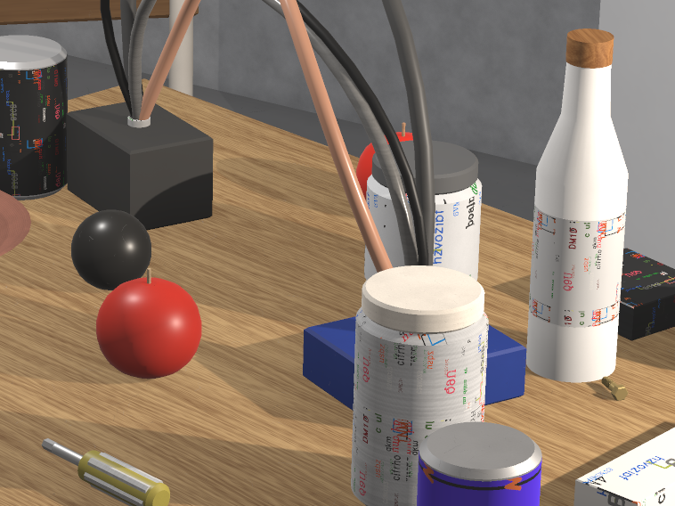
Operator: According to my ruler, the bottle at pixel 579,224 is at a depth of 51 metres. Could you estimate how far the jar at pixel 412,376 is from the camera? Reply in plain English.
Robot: Its depth is about 1.71 metres.
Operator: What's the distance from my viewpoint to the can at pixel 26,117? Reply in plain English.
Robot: It's about 2.19 metres away.
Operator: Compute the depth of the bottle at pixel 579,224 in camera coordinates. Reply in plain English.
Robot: I think there's been a mix-up: it looks like 1.9 metres, not 51 metres.
